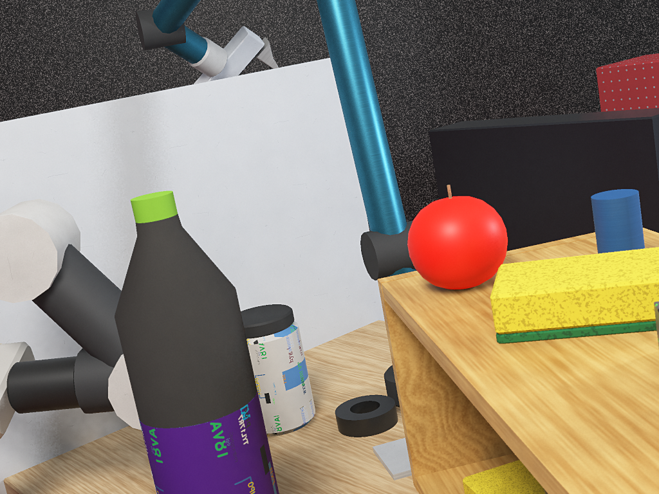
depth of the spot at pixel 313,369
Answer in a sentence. The spot at pixel 313,369 is at a depth of 1164 millimeters.
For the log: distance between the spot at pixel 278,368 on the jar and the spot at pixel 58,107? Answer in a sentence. A straight line from the spot at pixel 278,368 on the jar to the spot at pixel 58,107 would be 2554 millimeters long.
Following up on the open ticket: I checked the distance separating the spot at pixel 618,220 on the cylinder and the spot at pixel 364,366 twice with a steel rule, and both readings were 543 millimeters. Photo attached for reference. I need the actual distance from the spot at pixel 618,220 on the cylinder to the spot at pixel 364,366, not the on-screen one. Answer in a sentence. The straight-line distance between the spot at pixel 618,220 on the cylinder and the spot at pixel 364,366 is 543 millimeters.
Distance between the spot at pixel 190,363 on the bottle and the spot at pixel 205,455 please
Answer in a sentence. From the spot at pixel 190,363 on the bottle to the spot at pixel 205,455 it is 68 millimeters.
